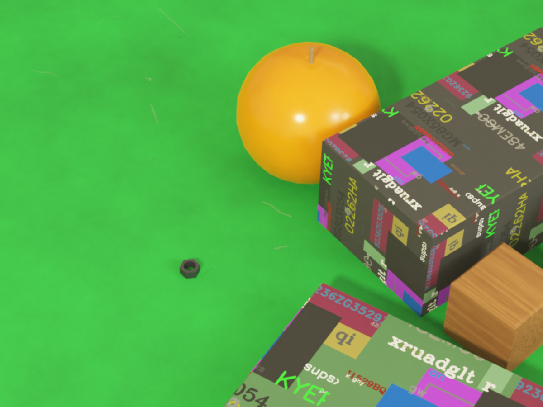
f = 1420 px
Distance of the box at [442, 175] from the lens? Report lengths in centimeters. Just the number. 73.9
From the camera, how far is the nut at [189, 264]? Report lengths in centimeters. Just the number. 77.4
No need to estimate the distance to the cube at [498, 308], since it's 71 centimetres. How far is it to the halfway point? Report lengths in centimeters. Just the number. 35.5
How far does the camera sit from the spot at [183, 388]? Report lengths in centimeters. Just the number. 72.3
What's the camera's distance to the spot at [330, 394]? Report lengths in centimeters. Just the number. 69
